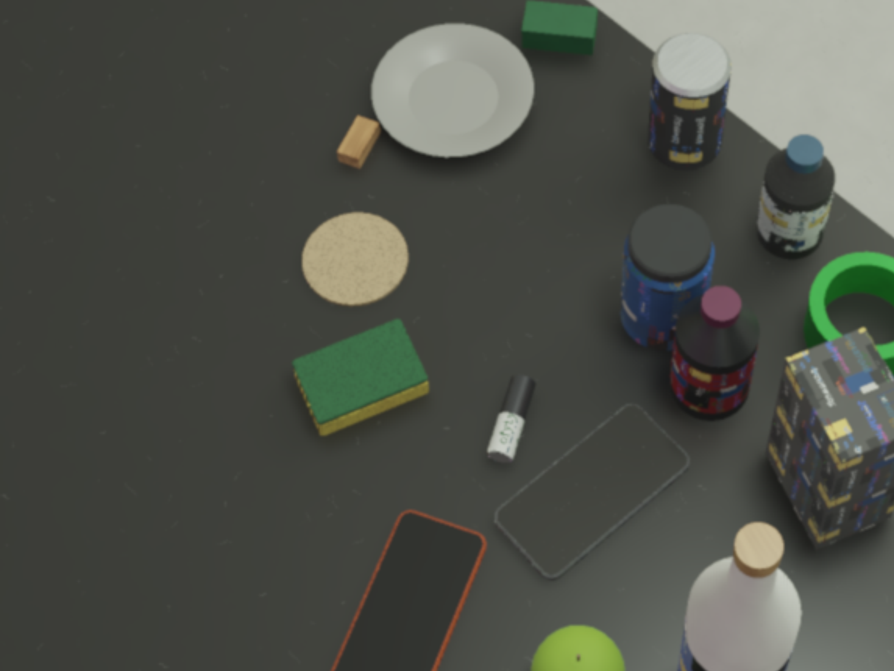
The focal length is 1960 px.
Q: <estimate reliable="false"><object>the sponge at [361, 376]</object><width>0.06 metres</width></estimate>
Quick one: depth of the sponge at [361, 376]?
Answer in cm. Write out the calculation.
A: True span ≈ 6.6 cm
Endpoints: (345, 338), (376, 412)
Span in the image = √((376 − 345)² + (412 − 338)²) = 80 px
Distance from the camera = focal length × true span ÷ span in the image = 1960 × 6.6 ÷ 80 = 161.7 cm
